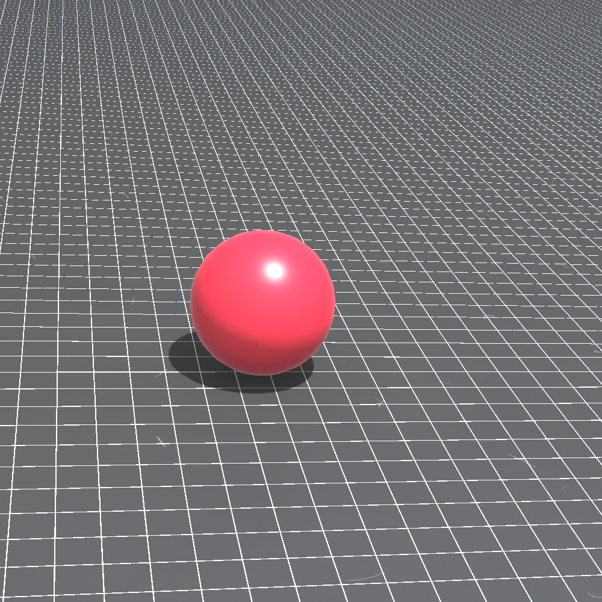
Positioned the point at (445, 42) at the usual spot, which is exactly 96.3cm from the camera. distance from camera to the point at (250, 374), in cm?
That's 37.3cm.

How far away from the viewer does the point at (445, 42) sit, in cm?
From what you told me, 96.3cm.

